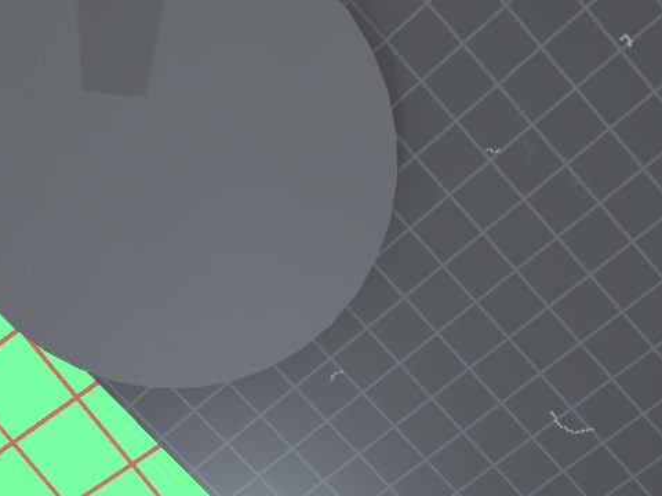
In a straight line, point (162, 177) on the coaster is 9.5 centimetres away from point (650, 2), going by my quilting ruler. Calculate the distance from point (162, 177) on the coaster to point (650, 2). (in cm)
That's given as 9.5 centimetres.
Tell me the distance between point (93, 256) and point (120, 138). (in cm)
It comes to 2.5 centimetres.
